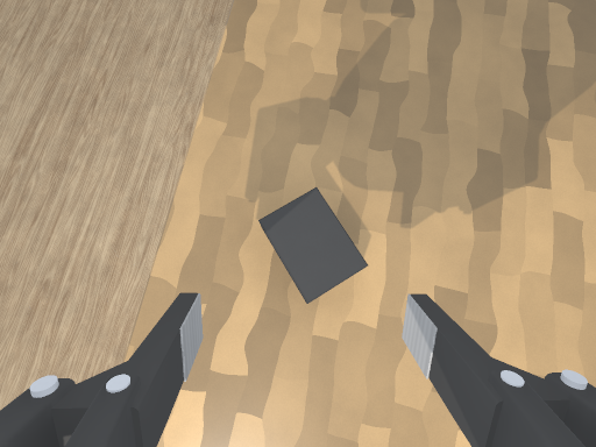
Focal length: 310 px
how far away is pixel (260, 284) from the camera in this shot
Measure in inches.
7.3 inches

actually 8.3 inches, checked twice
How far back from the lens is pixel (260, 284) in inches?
8.3 inches

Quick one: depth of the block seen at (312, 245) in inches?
7.5 inches

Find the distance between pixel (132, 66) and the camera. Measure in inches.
53.9 inches

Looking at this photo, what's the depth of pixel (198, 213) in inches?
8.8 inches

